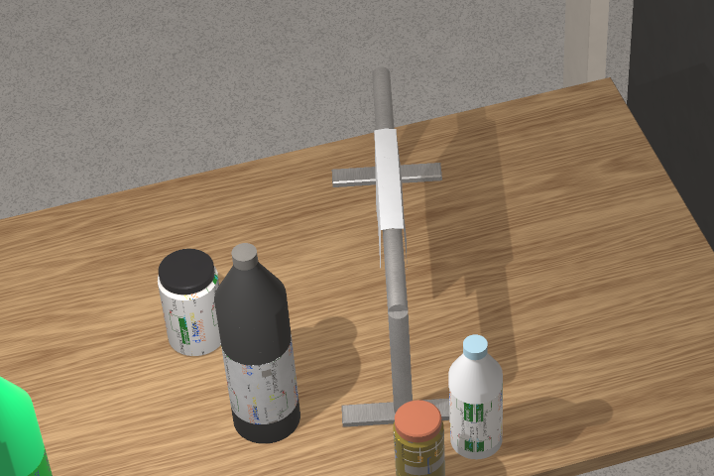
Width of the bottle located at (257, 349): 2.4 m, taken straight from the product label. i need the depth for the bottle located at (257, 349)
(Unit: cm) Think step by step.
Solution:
2.4 m can't be right, so I'll go by the picture.
Real size ≈ 8.6 cm
Endpoints: (221, 347), (291, 339)
Size in pixels = √((291 - 221)² + (347 - 339)²) = 70 px
Focal length ≈ 1910 px
Distance from the camera = focal length · real size / size in pixels = 1910 · 8.6 / 70 = 234.7 cm
